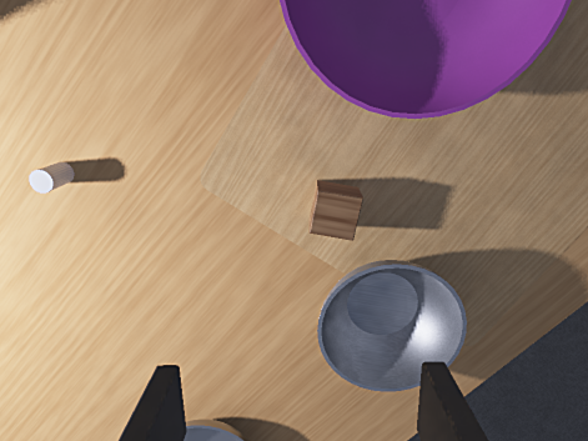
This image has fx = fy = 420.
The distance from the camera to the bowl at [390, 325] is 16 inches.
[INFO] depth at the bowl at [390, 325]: 16 inches
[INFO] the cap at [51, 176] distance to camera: 13.4 inches
